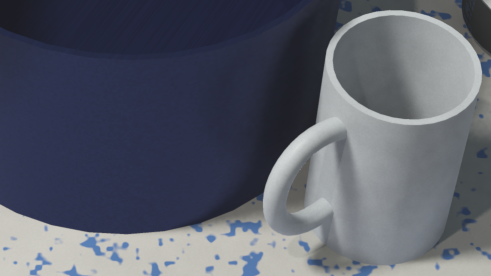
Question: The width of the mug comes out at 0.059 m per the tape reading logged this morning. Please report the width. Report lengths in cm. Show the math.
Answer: True span: about 5.9 cm (as stated)
There's nothing to calculate: the width is 5.9 cm.
